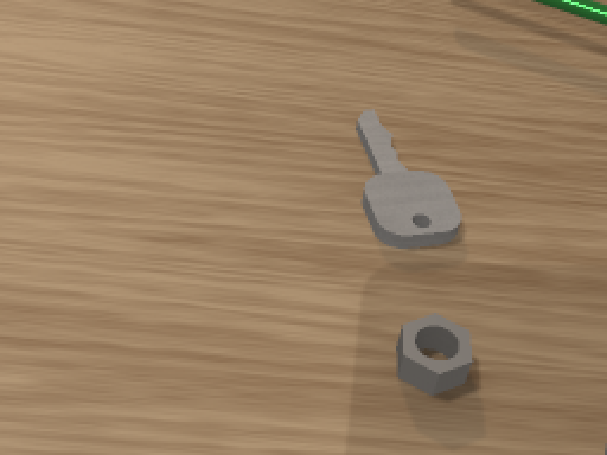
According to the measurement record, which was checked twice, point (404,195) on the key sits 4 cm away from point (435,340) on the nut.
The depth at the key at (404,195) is 25 cm.
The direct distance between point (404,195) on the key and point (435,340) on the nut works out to 4 cm.
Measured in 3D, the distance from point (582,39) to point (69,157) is 14 cm.
